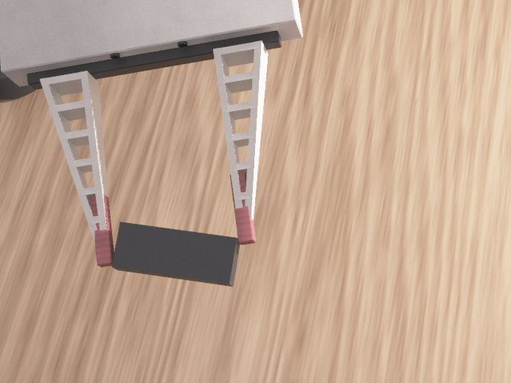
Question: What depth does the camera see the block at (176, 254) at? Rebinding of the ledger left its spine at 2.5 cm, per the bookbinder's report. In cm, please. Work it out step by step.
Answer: Actual span ≈ 5.9 cm
Edge pixels: (116, 245), (237, 262)
Apparent span = √((237 - 116)² + (262 - 245)²) = 122 px
Focal length ≈ 1310 px
Depth = focal length × actual span / apparent span = 1310 × 5.9 / 122 = 63.4 cm
